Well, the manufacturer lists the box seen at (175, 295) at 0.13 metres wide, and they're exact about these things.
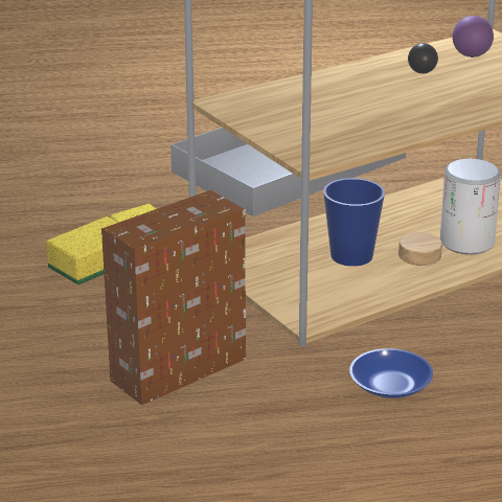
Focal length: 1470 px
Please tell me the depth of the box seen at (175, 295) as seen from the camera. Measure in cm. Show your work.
Actual size ≈ 13.0 cm (given)
Endpoints: (106, 301), (245, 293)
Apparent size = √((245 − 106)² + (301 − 293)²) = 139 px
Depth = focal length × actual size / apparent size = 1470 × 13.0 / 139 = 137.5 cm
